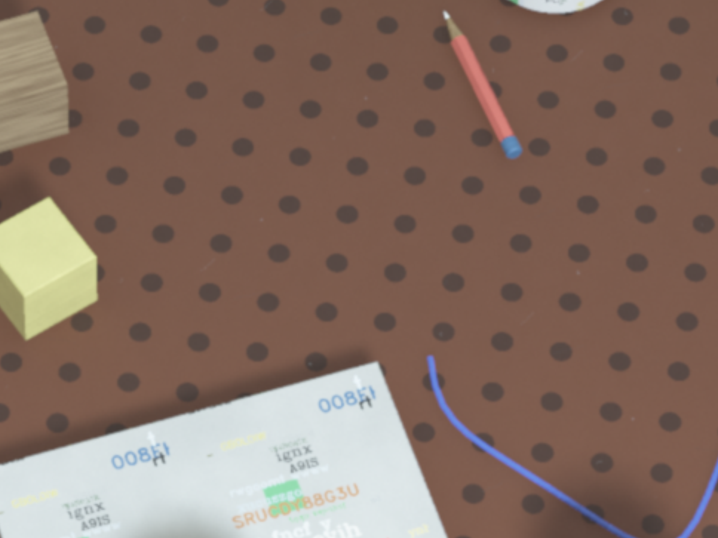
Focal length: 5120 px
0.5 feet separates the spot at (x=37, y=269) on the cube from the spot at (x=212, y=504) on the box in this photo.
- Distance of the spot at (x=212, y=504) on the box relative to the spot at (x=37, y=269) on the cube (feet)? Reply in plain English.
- 0.5 feet
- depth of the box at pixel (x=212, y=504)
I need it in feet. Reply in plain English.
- It's 8.2 feet away.
